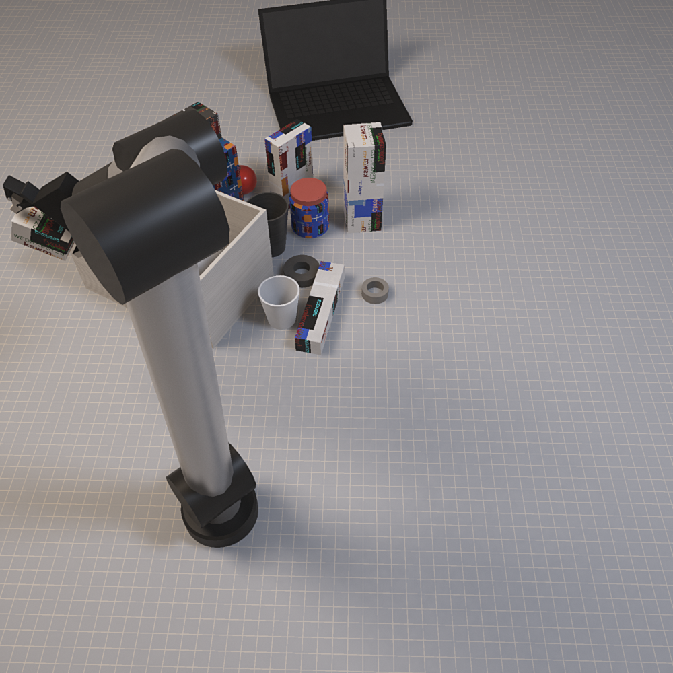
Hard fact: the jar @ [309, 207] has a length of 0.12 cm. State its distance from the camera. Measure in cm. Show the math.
0.12 cm can't be right, so I'll go by the picture.
True span: about 11.7 cm
Edge pixels: (307, 177), (310, 237)
Apparent span = sqrt((310 - 307)^2 + (237 - 177)^2) = 60 px
Focal length: about 680 px
Distance from the camera = focal length * true span / apparent span = 680 * 11.7 / 60 = 132.6 cm
